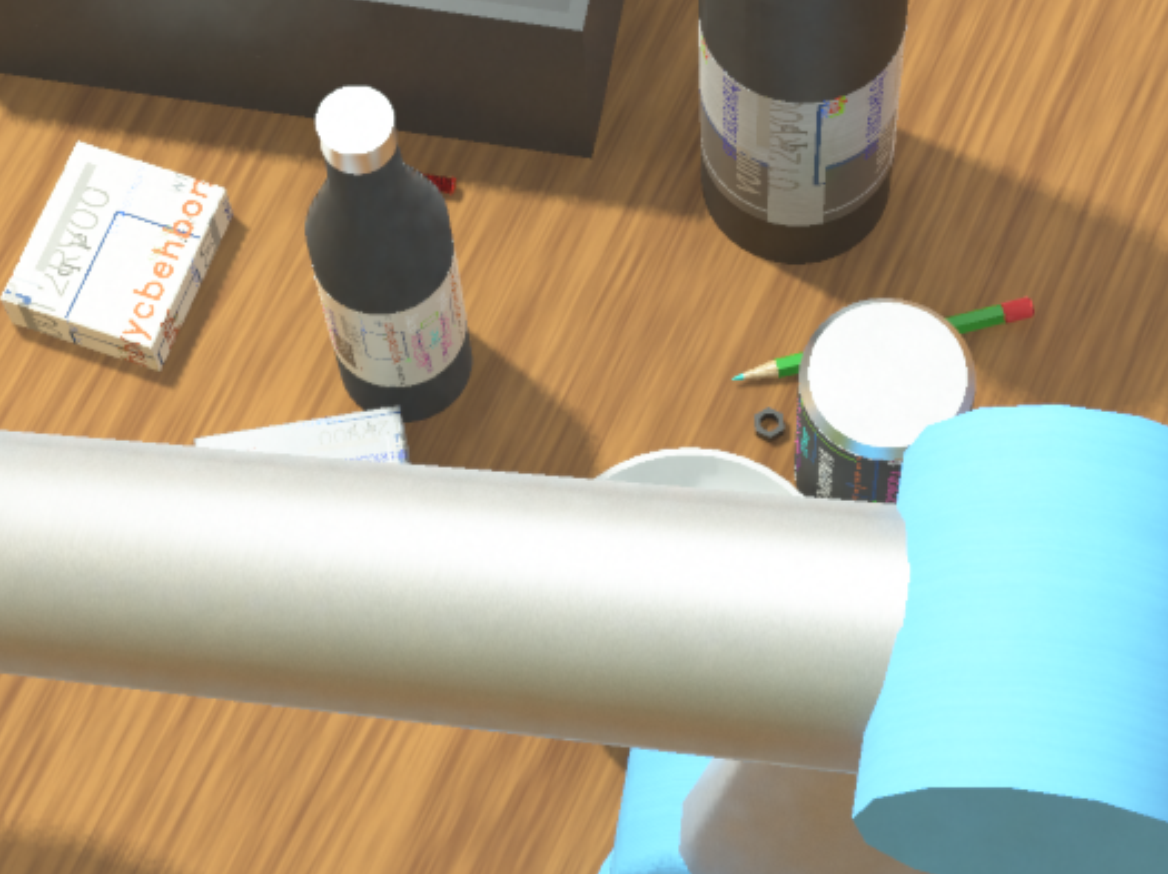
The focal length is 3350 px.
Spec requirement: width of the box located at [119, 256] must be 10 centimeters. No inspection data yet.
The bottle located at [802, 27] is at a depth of 134 centimeters.
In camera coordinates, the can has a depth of 139 centimeters.
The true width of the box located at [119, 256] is 8 centimeters.
